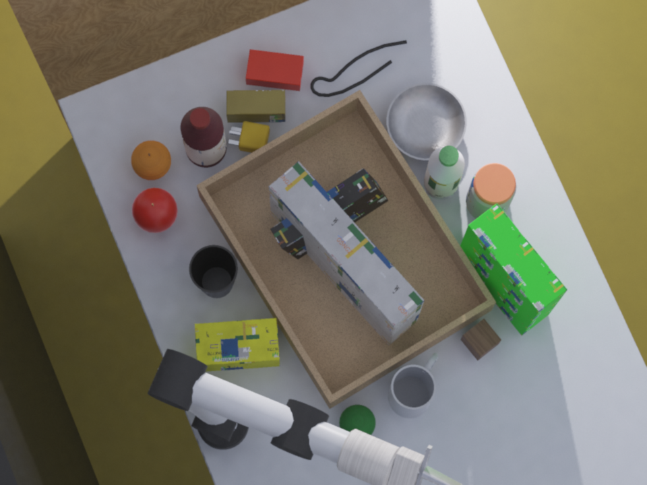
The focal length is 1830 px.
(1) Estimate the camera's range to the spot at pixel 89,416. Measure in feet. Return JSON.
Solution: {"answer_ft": 11.6}
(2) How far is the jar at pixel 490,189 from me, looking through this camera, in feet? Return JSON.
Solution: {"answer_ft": 9.2}
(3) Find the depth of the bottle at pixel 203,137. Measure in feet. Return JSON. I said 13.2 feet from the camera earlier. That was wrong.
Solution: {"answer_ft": 9.2}
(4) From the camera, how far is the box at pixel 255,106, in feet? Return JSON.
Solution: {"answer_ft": 9.5}
